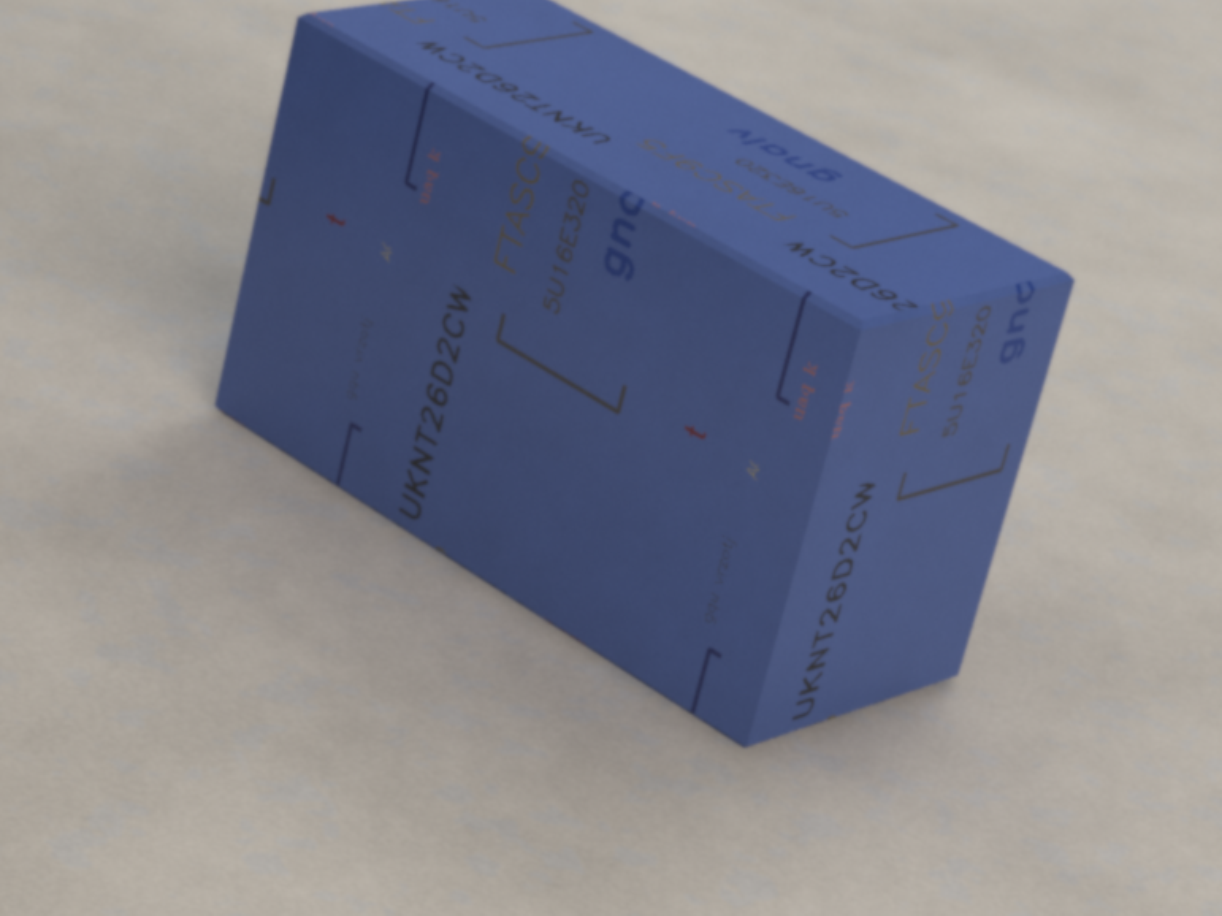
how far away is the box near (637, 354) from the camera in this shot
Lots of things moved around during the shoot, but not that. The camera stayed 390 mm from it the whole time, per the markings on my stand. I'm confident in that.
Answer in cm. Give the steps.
Distance from the camera = 39.0 cm (from the question)
There's nothing to calculate: the depth is 39.0 cm.
